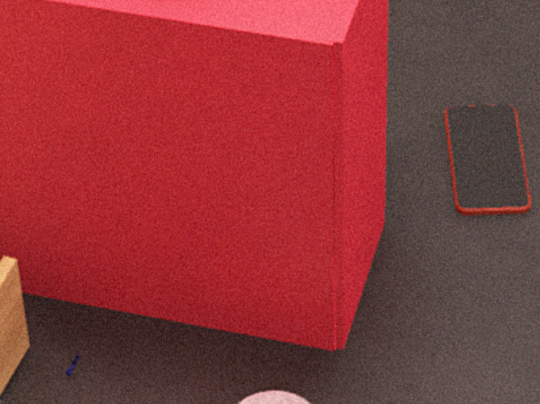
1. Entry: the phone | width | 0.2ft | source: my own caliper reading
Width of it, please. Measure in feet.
0.2ft
